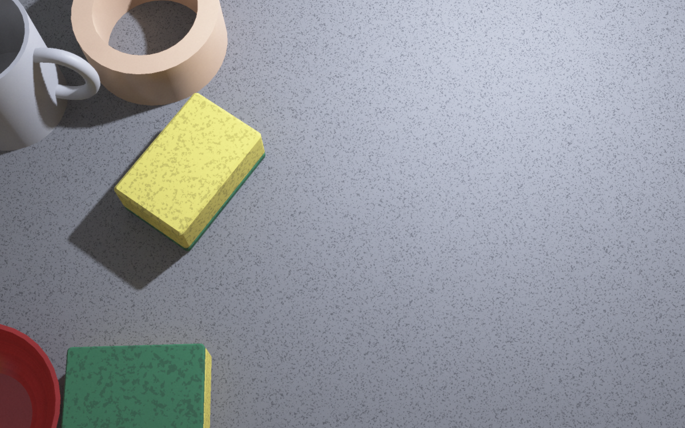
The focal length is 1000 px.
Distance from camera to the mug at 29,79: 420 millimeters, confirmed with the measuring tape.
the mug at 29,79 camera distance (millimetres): 420
